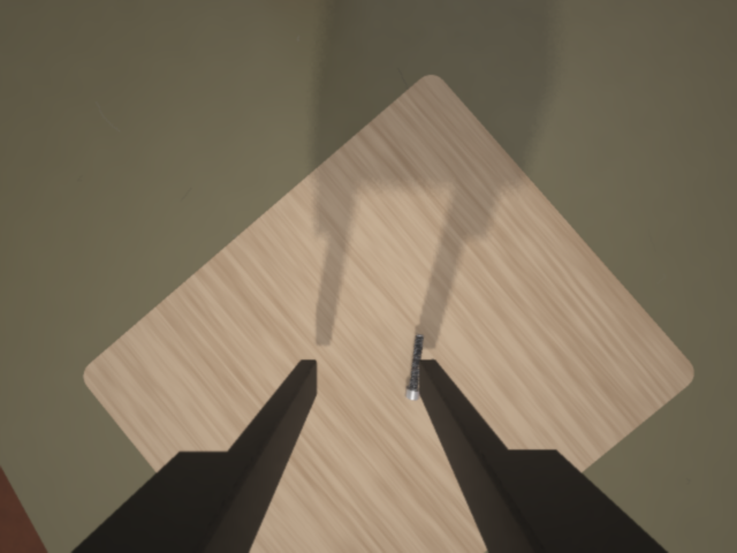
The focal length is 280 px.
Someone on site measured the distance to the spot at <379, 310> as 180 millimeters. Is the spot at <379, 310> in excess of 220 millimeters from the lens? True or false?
false
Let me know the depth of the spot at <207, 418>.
The depth is 183 millimeters.
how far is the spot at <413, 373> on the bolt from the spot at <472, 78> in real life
Straight line: 190 millimeters.
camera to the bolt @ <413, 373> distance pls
That's 172 millimeters.
